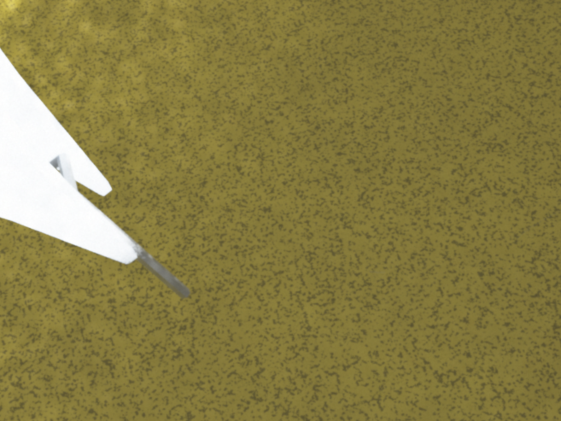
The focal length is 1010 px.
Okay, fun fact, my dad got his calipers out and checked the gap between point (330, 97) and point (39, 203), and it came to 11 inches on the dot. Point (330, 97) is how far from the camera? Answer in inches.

21.3 inches

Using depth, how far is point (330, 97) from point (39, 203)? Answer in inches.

11 inches

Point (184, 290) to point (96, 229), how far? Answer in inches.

2.2 inches

